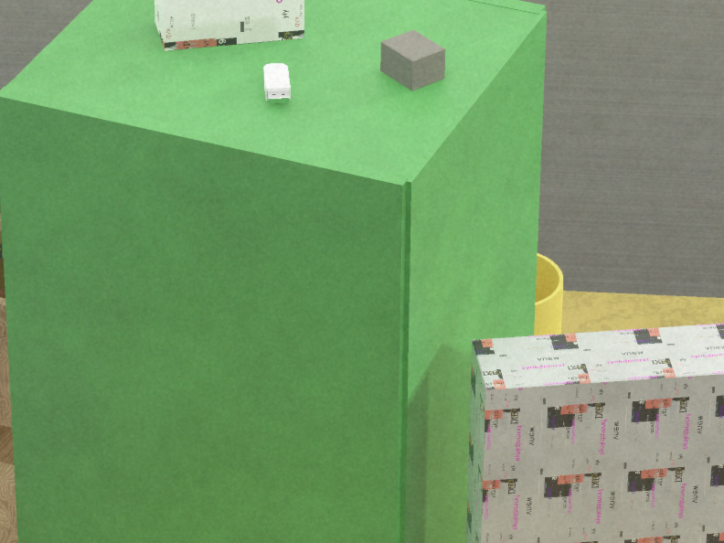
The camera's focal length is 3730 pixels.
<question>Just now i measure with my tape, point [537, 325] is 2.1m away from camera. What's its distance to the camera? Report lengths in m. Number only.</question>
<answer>2.1</answer>
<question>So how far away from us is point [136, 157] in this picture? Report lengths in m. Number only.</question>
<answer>1.8</answer>
